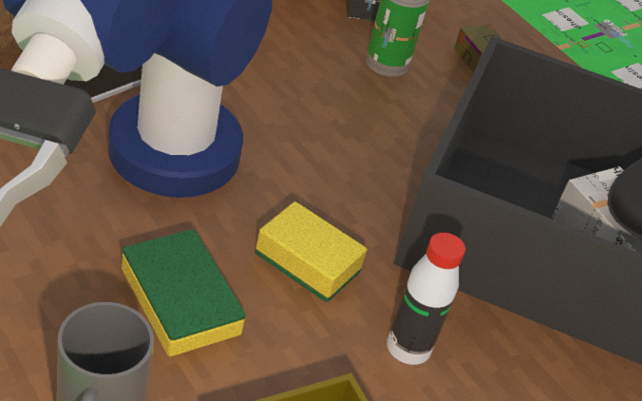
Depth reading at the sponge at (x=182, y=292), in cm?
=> 96.2 cm
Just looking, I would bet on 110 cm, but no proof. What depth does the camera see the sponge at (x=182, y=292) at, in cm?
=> 96.2 cm
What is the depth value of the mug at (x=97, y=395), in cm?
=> 80.3 cm
